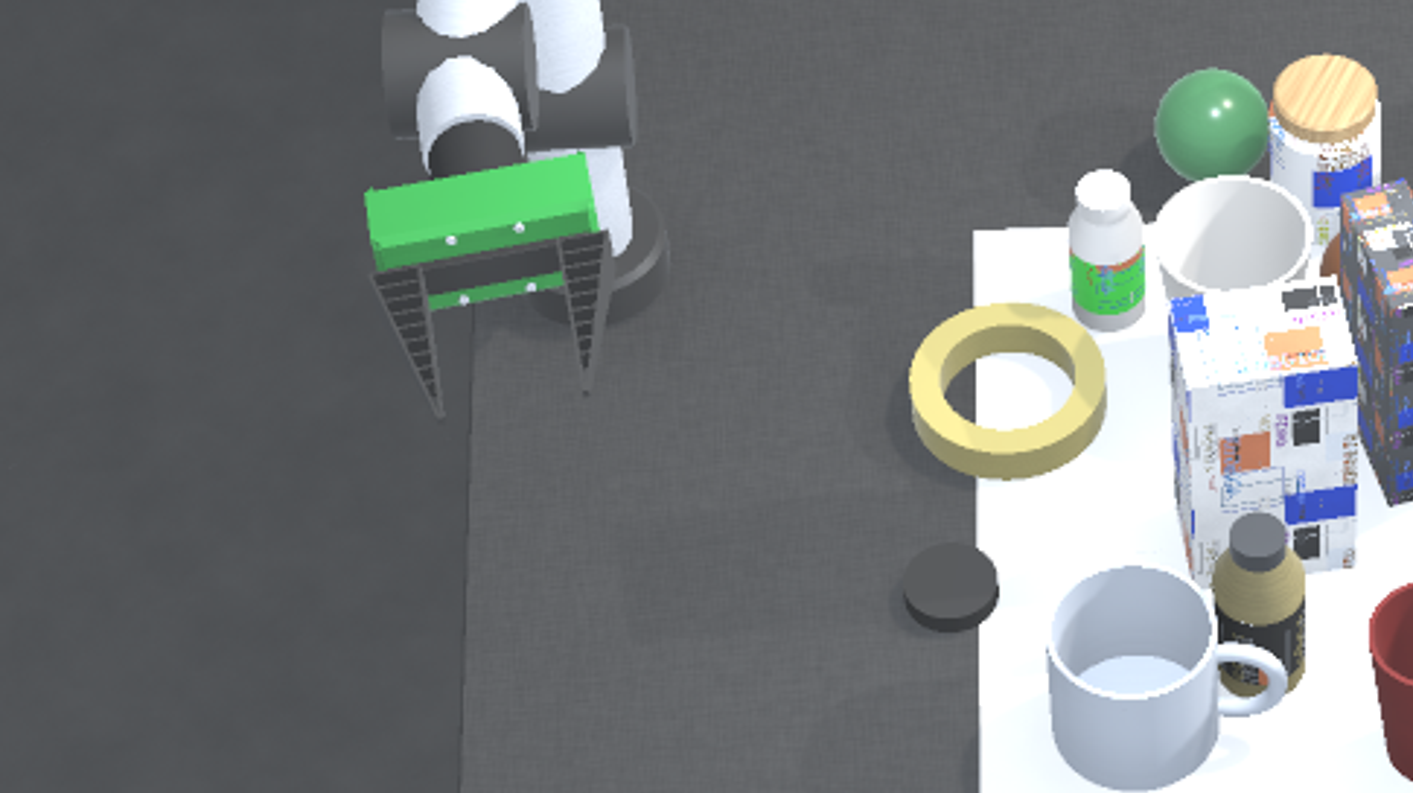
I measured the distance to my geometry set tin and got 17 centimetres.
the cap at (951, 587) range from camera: 288 centimetres
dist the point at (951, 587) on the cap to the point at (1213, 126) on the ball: 33 centimetres
